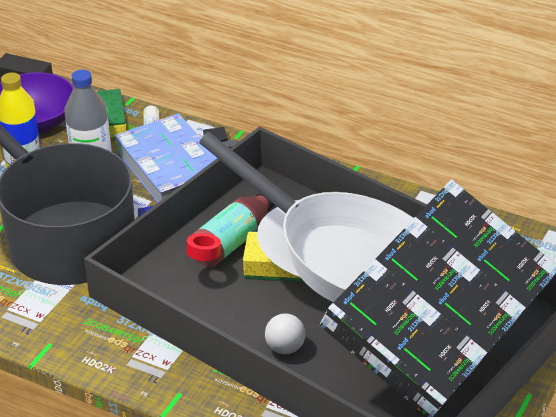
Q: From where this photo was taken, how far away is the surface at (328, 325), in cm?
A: 199 centimetres
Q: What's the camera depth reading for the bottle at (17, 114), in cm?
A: 240 centimetres
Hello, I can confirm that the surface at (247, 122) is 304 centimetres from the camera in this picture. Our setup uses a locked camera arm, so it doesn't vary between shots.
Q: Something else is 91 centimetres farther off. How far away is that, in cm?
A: 395 centimetres
